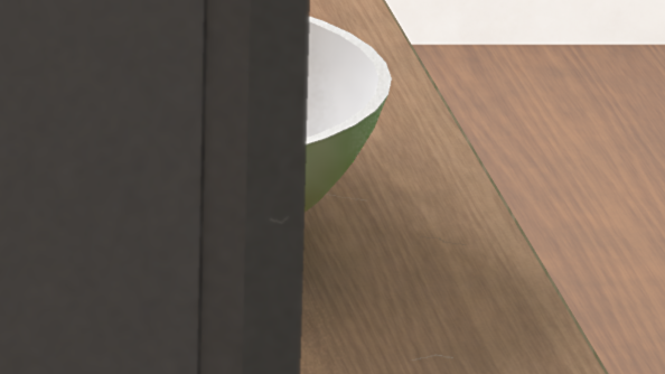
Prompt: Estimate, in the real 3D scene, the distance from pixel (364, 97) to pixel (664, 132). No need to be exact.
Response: About 98 in.

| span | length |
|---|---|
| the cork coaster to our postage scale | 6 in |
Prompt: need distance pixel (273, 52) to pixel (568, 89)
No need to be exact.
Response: About 125 in.

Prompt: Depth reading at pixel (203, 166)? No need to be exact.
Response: About 21 in.

